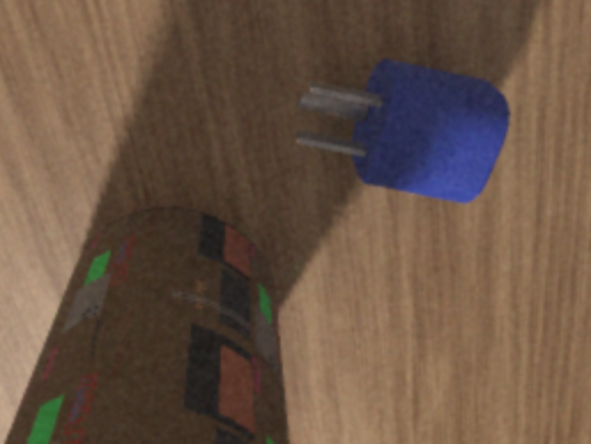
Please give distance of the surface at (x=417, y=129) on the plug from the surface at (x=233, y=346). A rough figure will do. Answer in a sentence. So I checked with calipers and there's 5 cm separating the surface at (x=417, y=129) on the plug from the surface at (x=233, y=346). I'll go with the given 5 cm.
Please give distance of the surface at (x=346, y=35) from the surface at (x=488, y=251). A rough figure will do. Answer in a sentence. It comes to 6 cm.
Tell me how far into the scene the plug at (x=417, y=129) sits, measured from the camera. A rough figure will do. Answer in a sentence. The depth is 13 cm.
